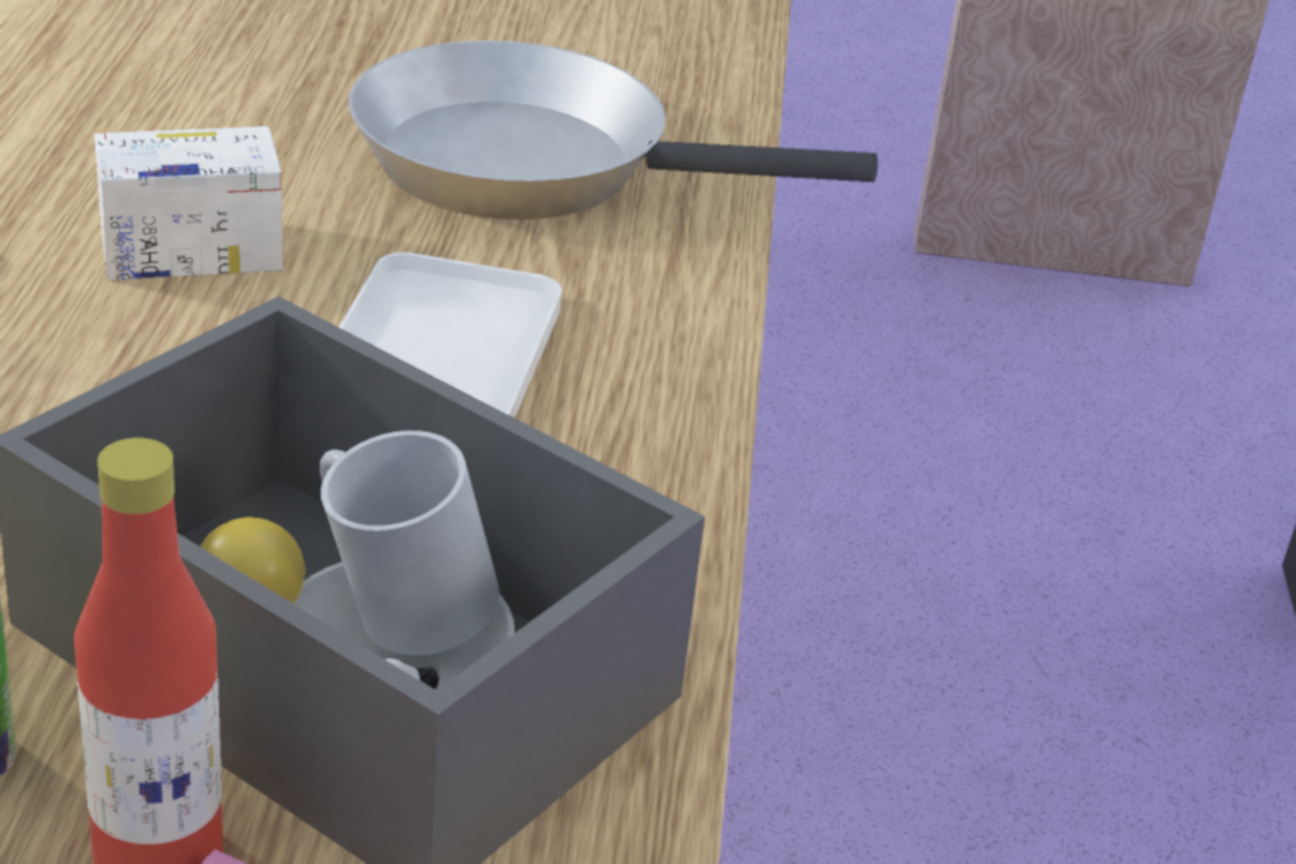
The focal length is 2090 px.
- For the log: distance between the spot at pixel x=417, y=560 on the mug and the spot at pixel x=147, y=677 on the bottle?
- ~187 mm
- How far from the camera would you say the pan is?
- ~1647 mm
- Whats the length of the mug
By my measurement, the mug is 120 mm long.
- 120 mm
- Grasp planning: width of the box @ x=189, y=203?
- ~123 mm
